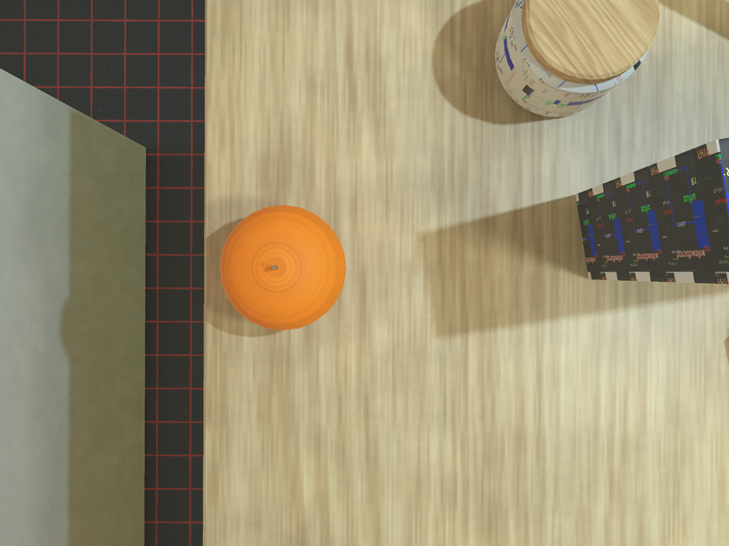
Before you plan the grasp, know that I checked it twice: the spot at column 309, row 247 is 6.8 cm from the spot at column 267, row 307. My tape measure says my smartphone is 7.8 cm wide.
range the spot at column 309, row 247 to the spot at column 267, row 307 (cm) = 6.8
